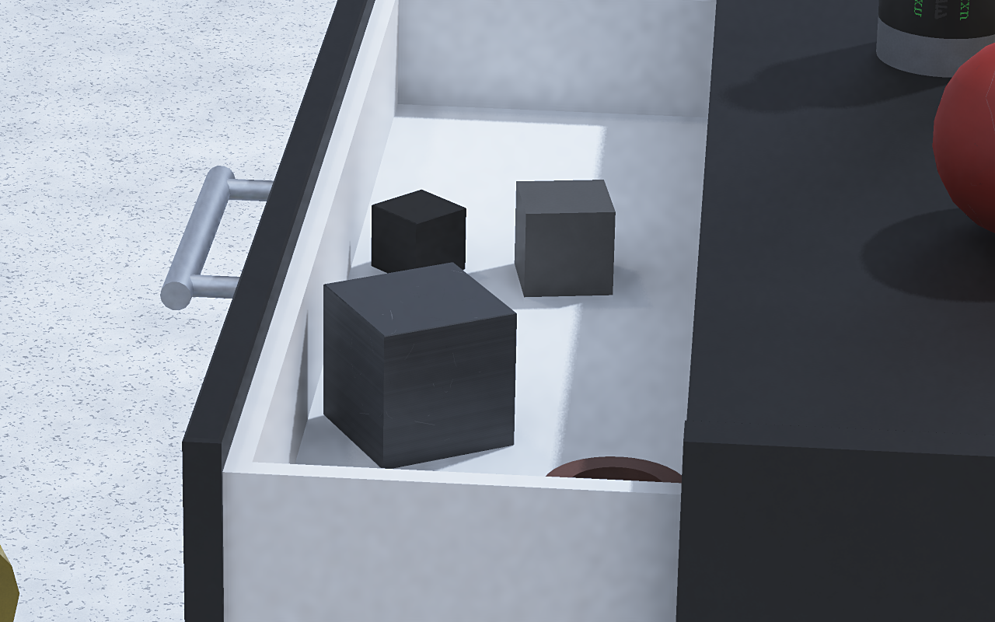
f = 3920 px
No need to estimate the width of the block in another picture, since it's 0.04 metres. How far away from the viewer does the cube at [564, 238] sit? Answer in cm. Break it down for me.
True size ≈ 3.8 cm
Endpoints: (514, 238), (614, 238)
Size in the image = 614 - 514 = 100 px
Distance from the camera = focal length · true size / size in the image = 3920 · 3.8 / 100 = 149.0 cm
